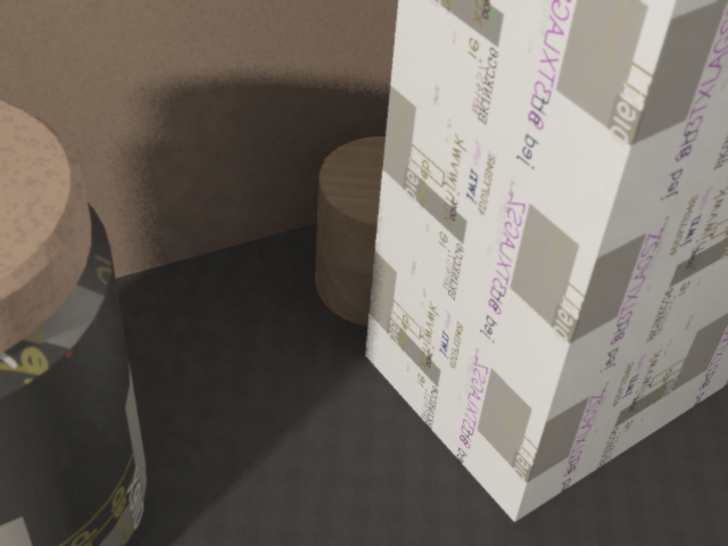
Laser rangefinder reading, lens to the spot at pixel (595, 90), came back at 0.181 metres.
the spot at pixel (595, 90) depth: 0.181 metres
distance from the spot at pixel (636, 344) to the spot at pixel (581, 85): 0.079 metres
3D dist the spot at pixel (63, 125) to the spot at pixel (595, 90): 0.154 metres
